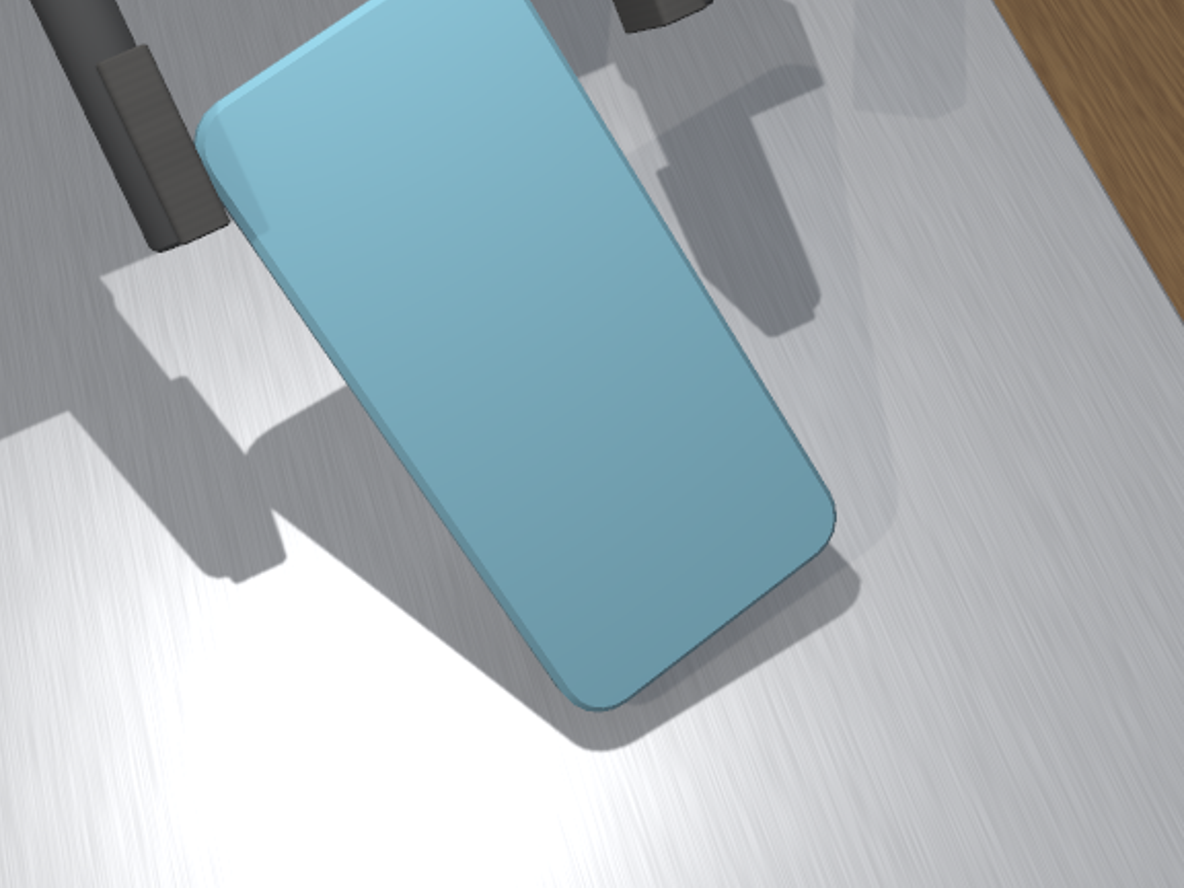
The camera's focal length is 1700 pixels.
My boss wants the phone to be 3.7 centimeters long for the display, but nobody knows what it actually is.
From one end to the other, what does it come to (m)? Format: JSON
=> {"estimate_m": 0.149}
